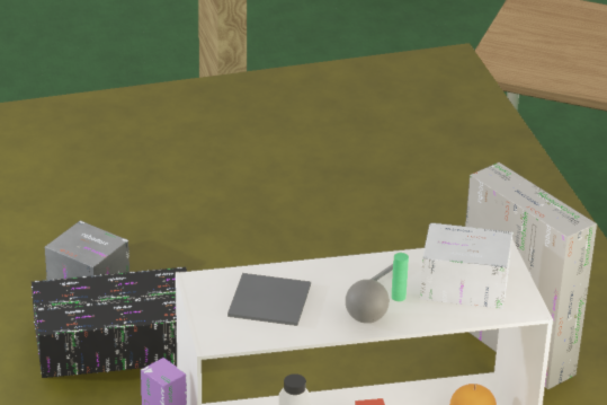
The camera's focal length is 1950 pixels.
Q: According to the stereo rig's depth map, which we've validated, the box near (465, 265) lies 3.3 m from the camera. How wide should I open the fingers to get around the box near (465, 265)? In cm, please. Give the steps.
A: Distance from the camera ≈ 330.0 cm (as stated)
Edges: (422, 261), (508, 270)
Size in the image = √((508 - 422)² + (270 - 261)²) = 86 px
True size = distance from the camera · size in the image / focal length = 330.0 · 86 / 1950 = 14.6 cm
